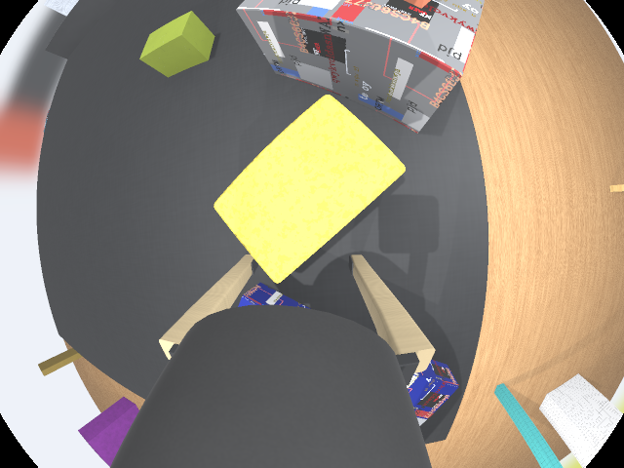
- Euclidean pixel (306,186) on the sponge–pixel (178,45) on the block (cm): 21.5
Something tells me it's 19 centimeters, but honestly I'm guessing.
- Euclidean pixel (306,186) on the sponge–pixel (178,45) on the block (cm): 21.5
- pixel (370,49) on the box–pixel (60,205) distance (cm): 63.2
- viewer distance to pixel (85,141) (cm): 23.9
